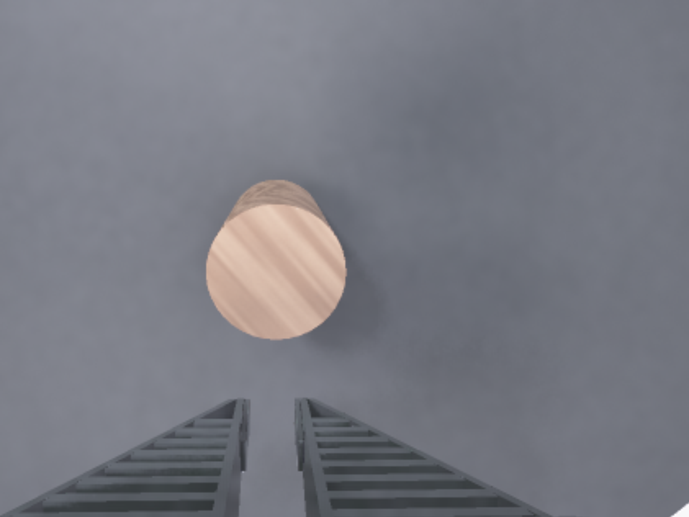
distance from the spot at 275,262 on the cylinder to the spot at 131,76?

11 centimetres

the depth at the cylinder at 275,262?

I'd say 13.6 centimetres.

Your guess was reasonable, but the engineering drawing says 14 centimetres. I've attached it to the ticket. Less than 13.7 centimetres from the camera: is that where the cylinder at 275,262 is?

no

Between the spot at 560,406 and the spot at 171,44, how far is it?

It comes to 23.5 centimetres.

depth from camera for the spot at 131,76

It's 19.5 centimetres away.

